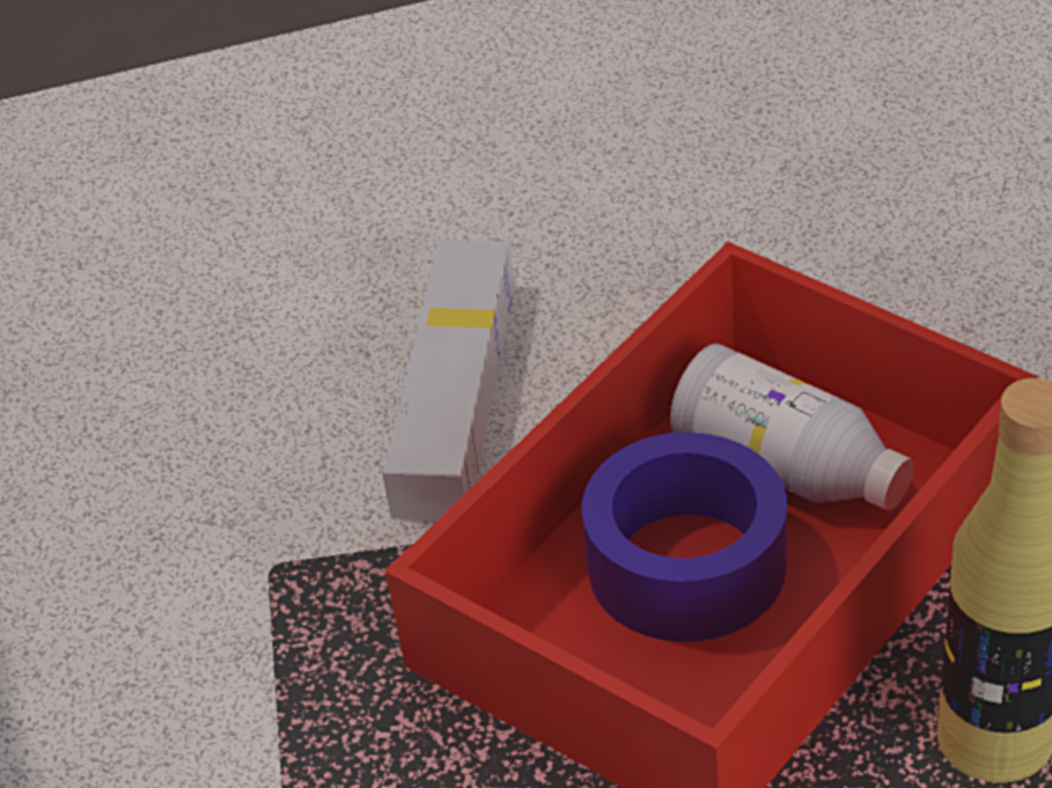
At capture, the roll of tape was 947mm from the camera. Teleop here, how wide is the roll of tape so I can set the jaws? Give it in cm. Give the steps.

Distance from the camera = 94.7 cm, as given
Opposite edges: (585, 537), (785, 537)
Size in pixels = 785 - 585 = 200 px
Focal length ≈ 2230 px
Actual size = distance from the camera · size in pixels / focal length = 94.7 · 200 / 2230 = 8.5 cm
